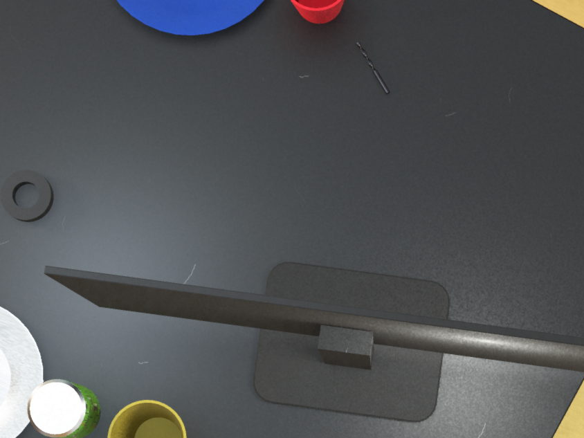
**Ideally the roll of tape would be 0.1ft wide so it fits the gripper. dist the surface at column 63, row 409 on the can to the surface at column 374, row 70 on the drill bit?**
Approximately 1.8ft.

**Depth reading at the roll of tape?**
Approximately 7.4ft.

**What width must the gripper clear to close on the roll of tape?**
Approximately 0.2ft.

